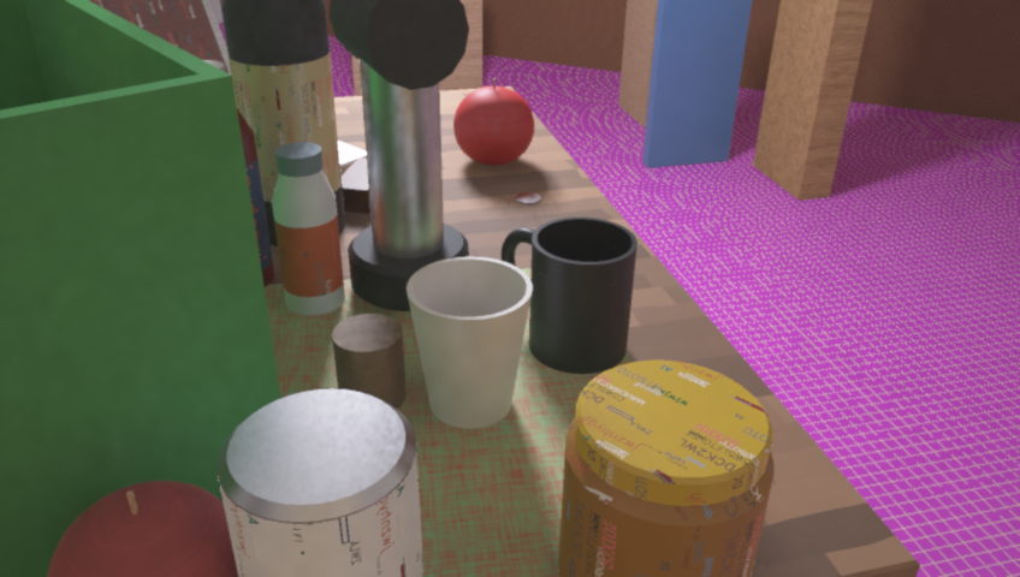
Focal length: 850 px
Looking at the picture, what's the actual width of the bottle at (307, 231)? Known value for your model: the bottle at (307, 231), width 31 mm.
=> 31 mm
